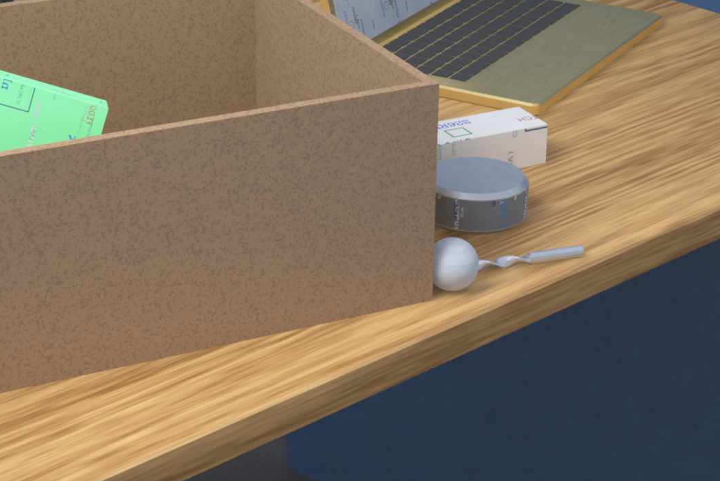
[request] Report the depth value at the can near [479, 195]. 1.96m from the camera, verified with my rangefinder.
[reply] 1.96m
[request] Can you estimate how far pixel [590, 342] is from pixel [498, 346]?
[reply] About 0.18m
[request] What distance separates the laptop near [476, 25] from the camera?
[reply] About 2.48m
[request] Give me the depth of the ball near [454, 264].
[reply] About 1.84m
